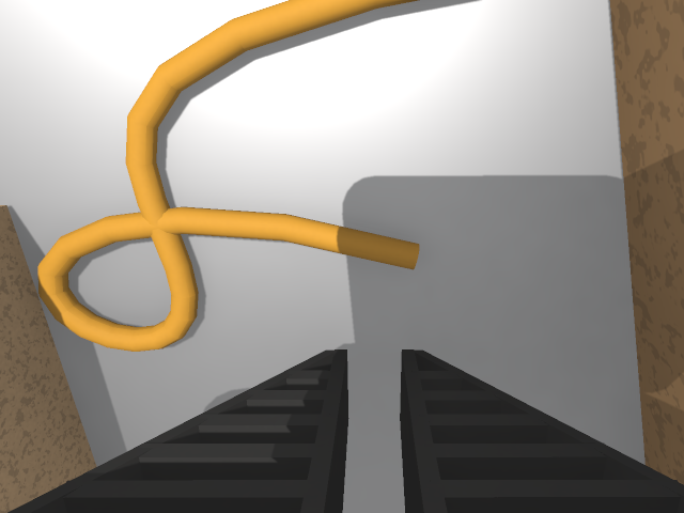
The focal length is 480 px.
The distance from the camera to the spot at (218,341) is 10 centimeters.
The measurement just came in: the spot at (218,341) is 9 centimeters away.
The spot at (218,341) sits 9 centimeters from the camera.
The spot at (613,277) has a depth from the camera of 7.9 centimeters.
